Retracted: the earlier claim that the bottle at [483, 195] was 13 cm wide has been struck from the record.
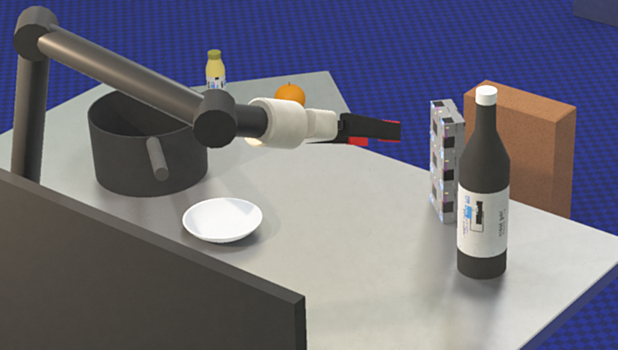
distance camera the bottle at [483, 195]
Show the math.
Physical size ≈ 7.4 cm
Edge pixels: (458, 182), (508, 183)
Apparent size = √((508 - 458)² + (183 - 182)²) = 50 px
Focal length ≈ 1600 px
Depth = focal length × physical size / apparent size = 1600 × 7.4 / 50 = 236.8 cm
